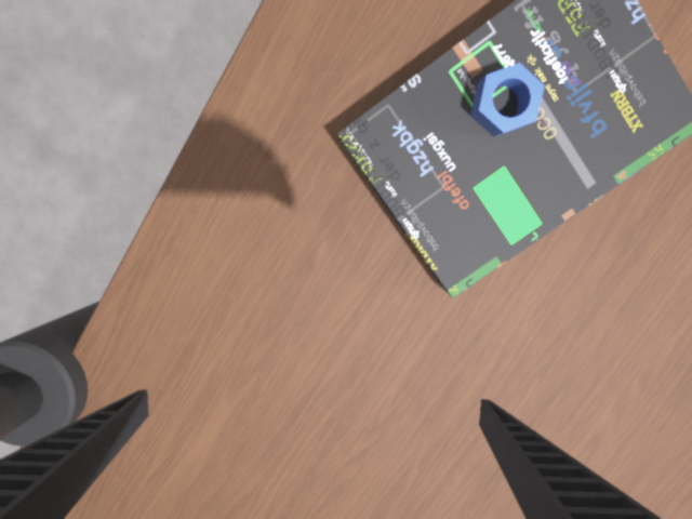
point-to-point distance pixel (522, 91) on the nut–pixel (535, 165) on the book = 2.1in
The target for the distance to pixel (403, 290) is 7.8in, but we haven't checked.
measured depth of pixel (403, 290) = 13.6in
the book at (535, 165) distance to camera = 11.9in
